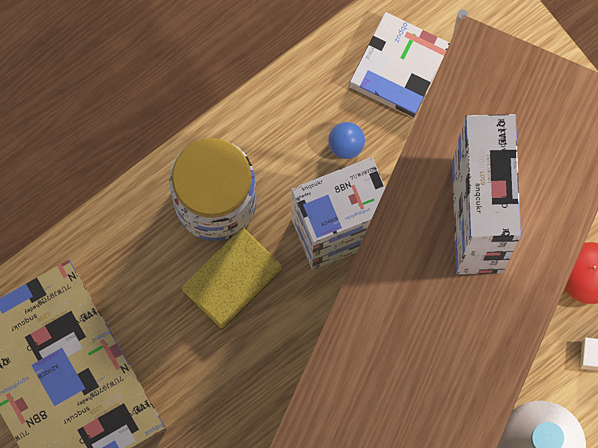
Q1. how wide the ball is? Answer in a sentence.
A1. That'd be about 0.04 metres.

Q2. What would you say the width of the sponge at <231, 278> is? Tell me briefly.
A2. Somewhere near 0.06 metres.

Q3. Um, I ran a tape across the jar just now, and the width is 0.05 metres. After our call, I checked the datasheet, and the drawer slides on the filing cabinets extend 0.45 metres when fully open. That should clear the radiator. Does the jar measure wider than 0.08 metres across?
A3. no

